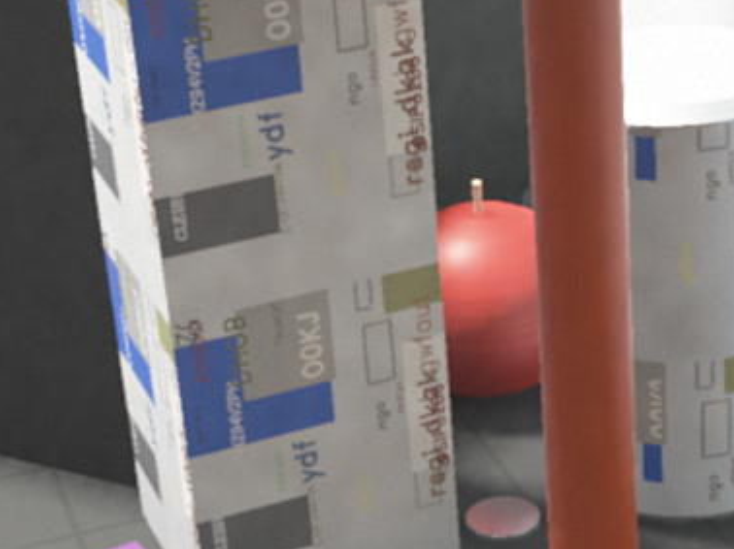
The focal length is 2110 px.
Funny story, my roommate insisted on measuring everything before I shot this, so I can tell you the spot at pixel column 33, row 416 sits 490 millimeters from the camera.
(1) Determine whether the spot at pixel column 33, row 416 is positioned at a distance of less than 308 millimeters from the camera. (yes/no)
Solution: no
